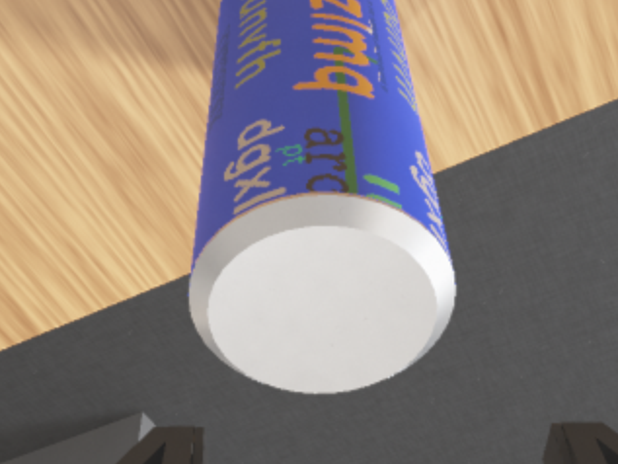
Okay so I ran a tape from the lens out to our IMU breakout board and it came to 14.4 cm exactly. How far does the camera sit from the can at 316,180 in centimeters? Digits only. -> 17.5
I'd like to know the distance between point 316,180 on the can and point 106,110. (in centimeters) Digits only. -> 15.3
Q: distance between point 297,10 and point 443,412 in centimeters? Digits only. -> 126.1
